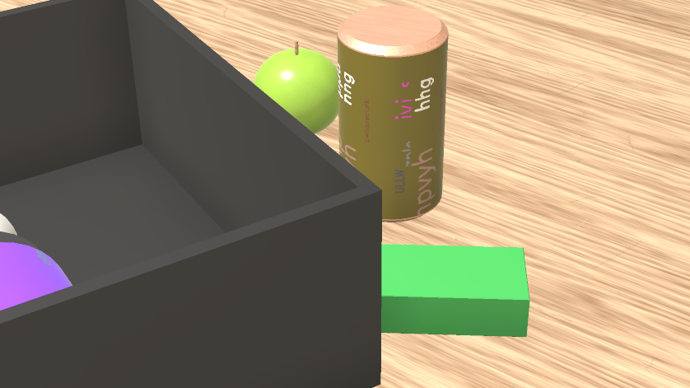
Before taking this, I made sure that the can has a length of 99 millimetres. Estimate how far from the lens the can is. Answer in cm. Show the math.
Real span ≈ 9.9 cm (from the question)
Endpoints: (393, 5), (393, 222)
Span in the image = 222 - 5 = 217 px
Focal length ≈ 1170 px
Distance = focal length * real span / span in the image = 1170 * 9.9 / 217 = 53.4 cm
